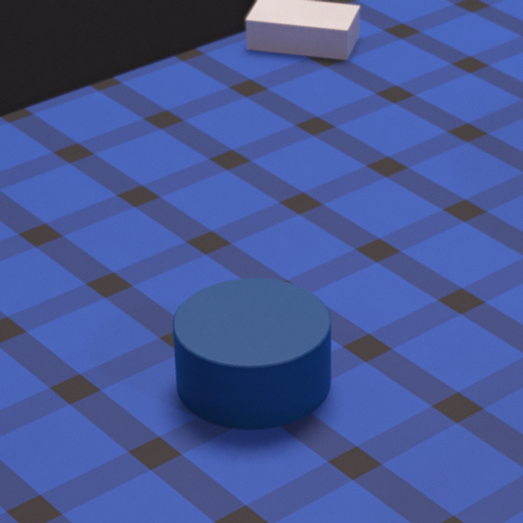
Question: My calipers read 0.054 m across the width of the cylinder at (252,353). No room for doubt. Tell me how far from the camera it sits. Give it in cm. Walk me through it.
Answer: Real span = 5.4 cm (from the question)
Edges: (174, 354), (331, 354)
Apparent span = 331 - 174 = 157 px
Focal length ≈ 1780 px
Distance from the camera = focal length × real span / apparent span = 1780 × 5.4 / 157 = 61.2 cm
